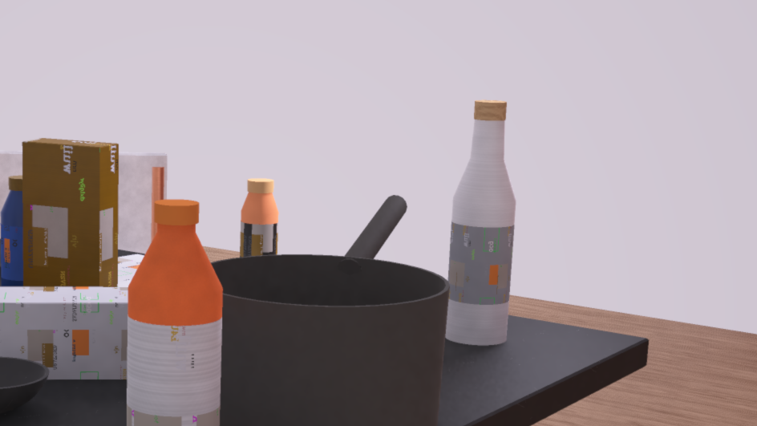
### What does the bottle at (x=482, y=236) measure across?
Roughly 0.2 feet.

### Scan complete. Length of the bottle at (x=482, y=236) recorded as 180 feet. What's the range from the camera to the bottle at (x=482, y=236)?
Roughly 4.5 feet.

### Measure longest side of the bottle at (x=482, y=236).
That 180 feet doesn't fit this picture. I'd estimate 0.8 feet.

